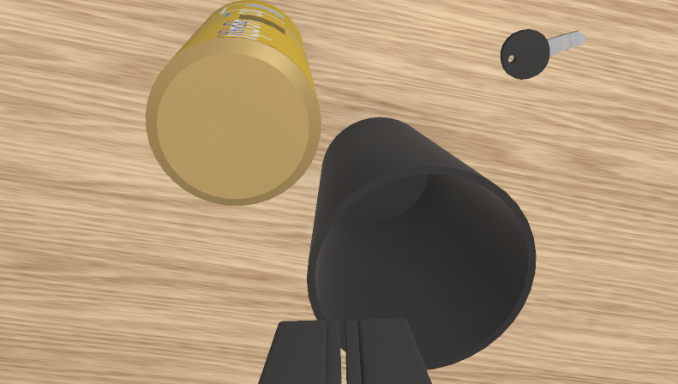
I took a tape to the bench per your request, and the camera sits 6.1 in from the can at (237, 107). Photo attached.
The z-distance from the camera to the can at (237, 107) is 6.1 in.
